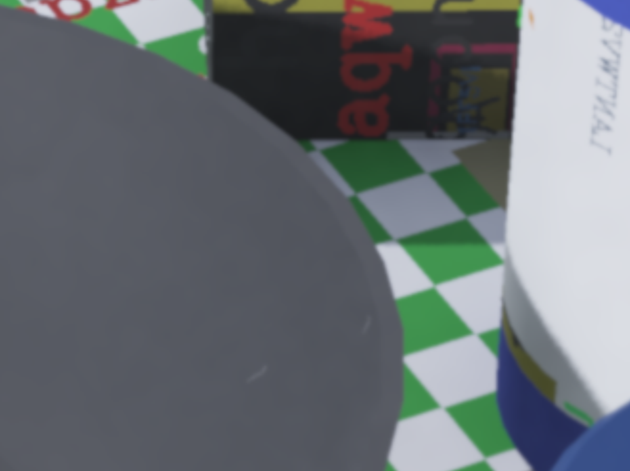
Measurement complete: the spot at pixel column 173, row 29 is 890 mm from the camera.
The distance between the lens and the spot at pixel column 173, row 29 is 890 mm.
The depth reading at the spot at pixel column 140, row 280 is 783 mm.
